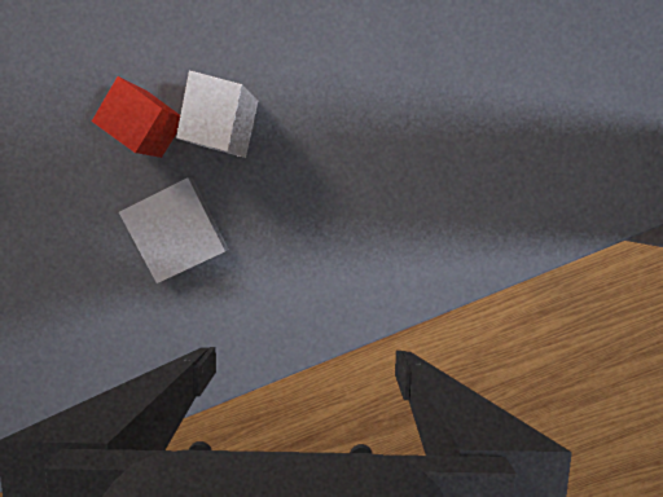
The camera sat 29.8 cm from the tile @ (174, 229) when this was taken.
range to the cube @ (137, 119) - 25.8 cm
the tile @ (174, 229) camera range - 29.8 cm
